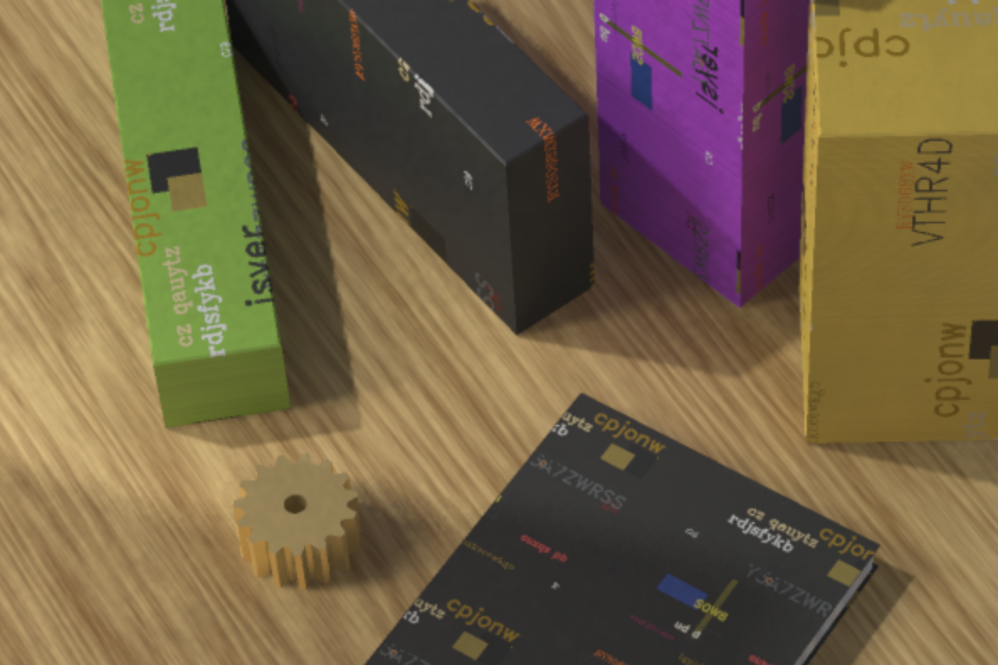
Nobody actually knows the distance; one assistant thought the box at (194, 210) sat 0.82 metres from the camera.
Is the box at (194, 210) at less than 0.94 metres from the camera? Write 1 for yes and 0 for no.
0
